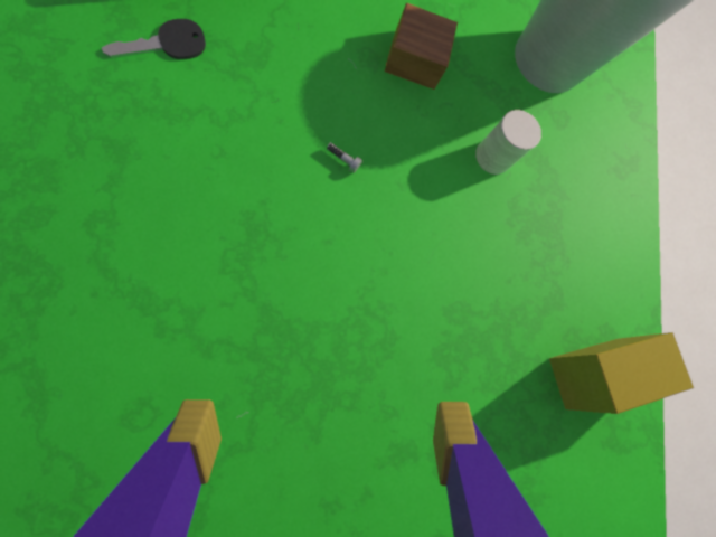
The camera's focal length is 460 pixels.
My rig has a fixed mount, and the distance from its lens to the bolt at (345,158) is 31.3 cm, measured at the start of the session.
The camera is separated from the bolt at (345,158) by 31.3 cm.
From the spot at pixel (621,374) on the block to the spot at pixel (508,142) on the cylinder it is 16 cm.
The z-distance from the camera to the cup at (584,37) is 30.9 cm.
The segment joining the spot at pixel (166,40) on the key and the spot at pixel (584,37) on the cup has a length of 28.3 cm.
